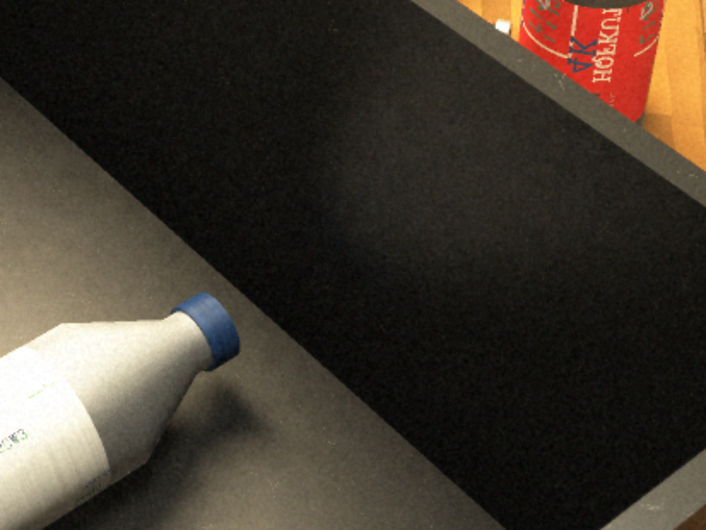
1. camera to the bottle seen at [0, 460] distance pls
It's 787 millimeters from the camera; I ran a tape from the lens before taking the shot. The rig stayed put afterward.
787 millimeters
